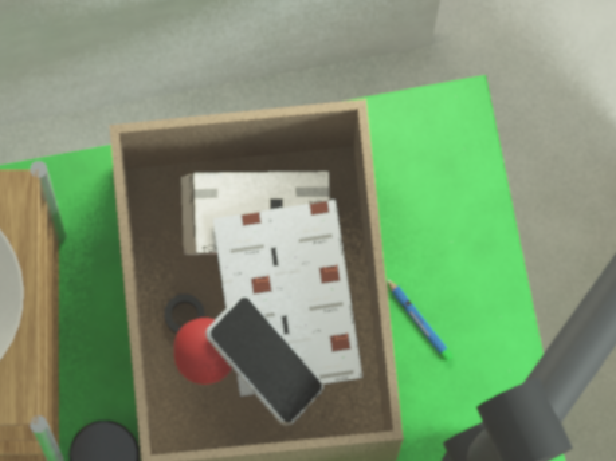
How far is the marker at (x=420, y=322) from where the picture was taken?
~4.43 m

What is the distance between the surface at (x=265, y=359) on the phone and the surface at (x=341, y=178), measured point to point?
~0.33 m

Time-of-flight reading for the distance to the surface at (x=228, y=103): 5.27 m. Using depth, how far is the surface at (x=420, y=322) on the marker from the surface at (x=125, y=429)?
~0.38 m

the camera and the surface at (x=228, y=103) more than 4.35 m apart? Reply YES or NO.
YES

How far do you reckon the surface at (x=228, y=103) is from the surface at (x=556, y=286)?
~0.54 m

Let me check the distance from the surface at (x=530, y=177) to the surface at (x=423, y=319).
~0.86 m

